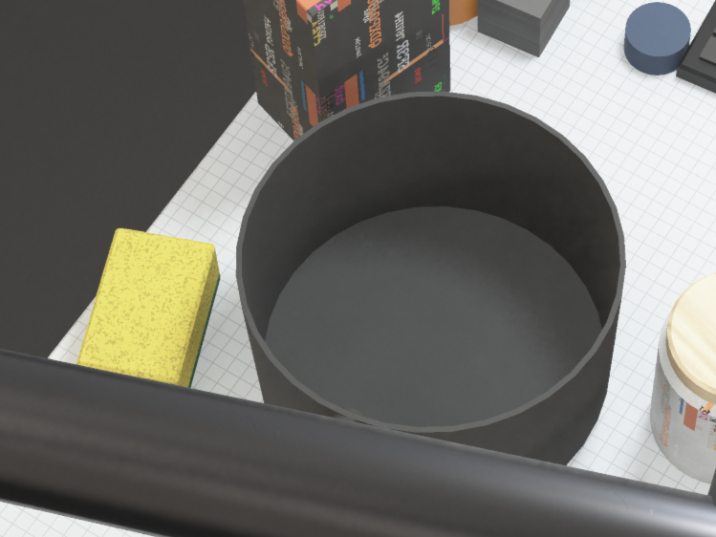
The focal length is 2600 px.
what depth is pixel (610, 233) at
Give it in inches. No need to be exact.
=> 53
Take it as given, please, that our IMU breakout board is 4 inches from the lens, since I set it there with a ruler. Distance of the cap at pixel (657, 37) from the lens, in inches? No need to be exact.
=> 59
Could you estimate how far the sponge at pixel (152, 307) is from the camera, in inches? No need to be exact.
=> 56
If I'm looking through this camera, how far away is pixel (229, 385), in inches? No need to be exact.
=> 56
